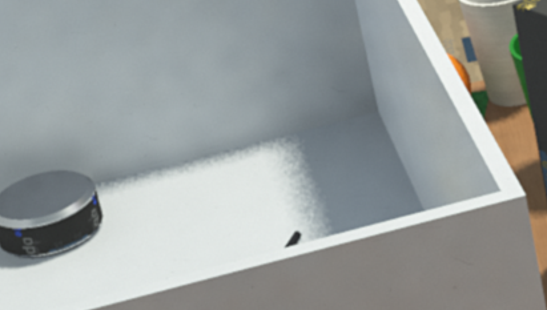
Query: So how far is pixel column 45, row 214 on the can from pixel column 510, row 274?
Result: 0.58 meters
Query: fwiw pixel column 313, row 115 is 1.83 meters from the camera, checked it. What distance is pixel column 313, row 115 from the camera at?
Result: 1.83 meters
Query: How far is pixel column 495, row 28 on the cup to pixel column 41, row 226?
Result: 0.39 meters
